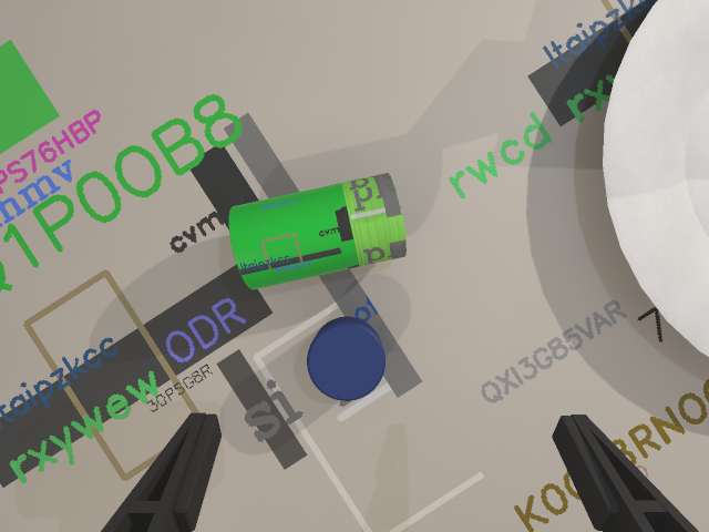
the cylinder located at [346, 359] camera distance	15.9 centimetres.
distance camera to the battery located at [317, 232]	14.7 centimetres.
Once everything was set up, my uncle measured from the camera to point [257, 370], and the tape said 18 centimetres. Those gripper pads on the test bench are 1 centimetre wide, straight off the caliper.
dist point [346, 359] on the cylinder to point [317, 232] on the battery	5 centimetres.
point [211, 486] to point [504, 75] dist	21.6 centimetres.
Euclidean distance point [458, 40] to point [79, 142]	16.9 centimetres.
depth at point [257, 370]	18 centimetres.
